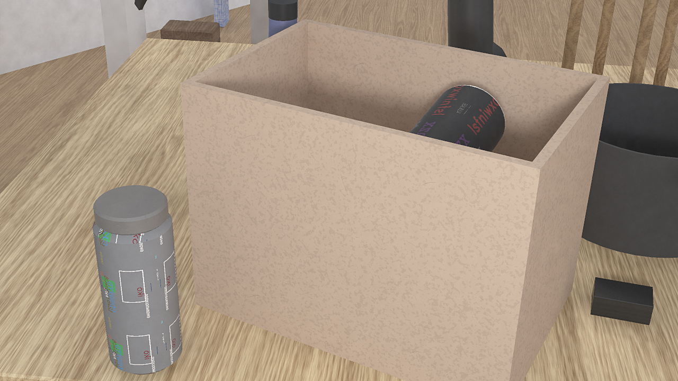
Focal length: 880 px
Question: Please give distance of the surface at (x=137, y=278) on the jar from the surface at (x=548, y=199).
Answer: 31.6 centimetres

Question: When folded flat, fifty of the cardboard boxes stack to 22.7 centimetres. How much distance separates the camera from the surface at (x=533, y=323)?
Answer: 71.1 centimetres

